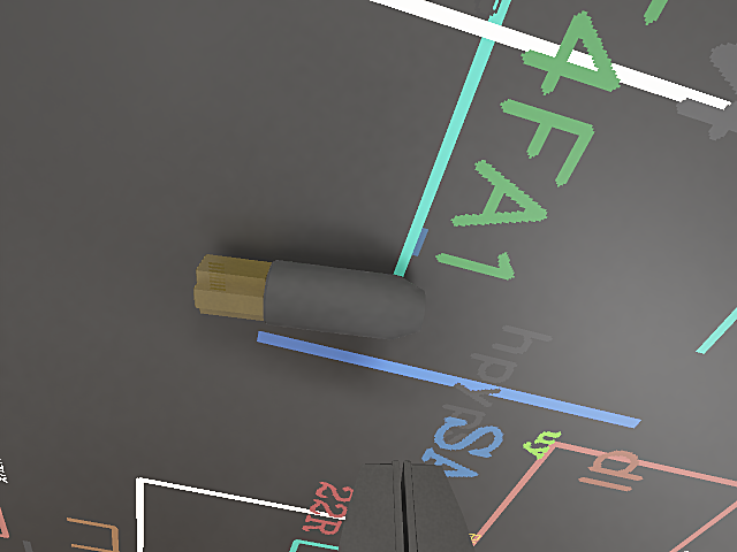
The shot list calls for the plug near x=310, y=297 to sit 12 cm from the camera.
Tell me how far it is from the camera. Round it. 10 cm.
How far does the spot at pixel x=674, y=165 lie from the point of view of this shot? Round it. 9 cm.
